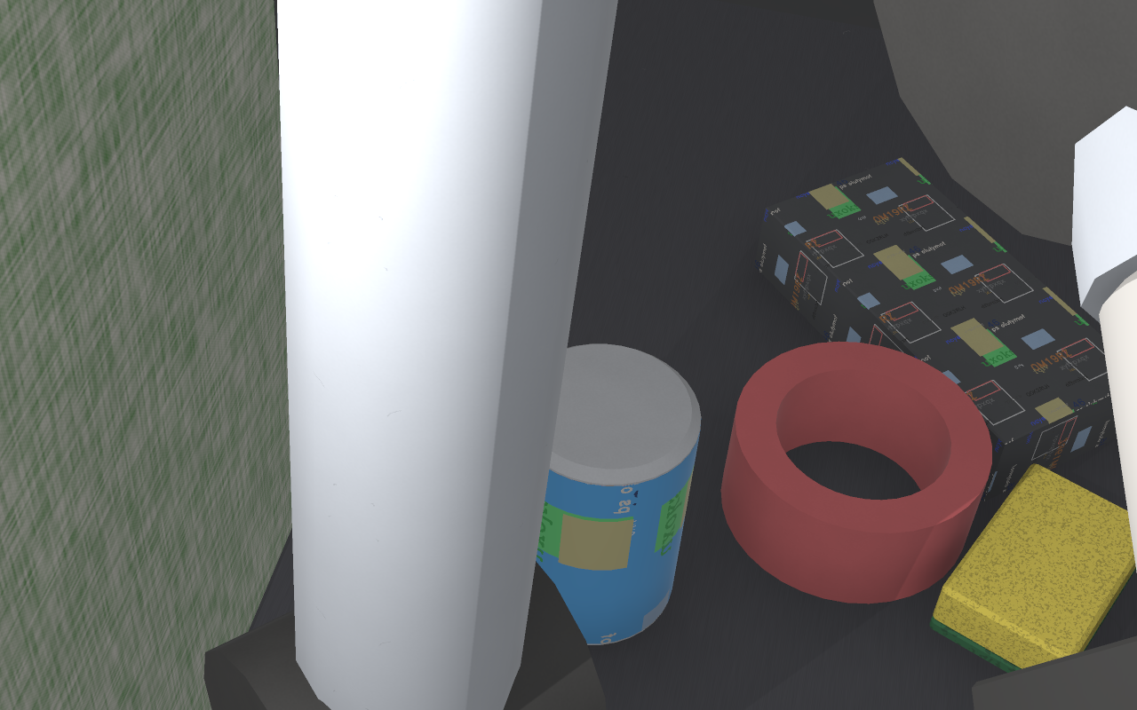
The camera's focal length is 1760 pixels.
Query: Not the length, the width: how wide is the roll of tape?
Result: About 0.107 m
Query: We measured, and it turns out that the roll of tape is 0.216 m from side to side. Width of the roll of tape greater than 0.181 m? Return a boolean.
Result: True
